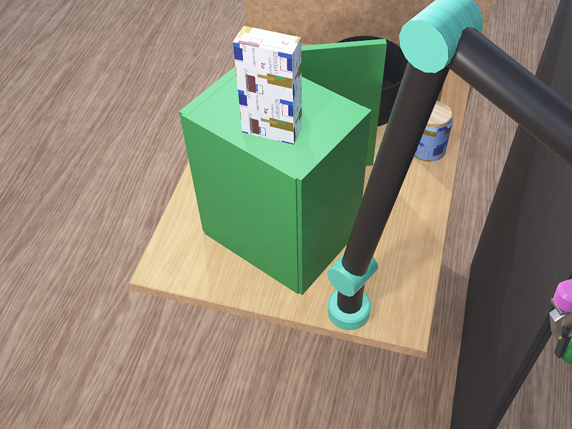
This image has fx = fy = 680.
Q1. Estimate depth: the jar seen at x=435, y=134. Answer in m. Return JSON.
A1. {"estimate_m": 1.446}

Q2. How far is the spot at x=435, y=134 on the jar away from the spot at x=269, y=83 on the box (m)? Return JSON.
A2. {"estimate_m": 0.556}

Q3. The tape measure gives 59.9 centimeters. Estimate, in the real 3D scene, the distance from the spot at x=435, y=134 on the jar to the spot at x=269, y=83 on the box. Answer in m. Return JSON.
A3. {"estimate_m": 0.599}

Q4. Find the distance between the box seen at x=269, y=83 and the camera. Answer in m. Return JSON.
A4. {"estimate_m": 1.089}

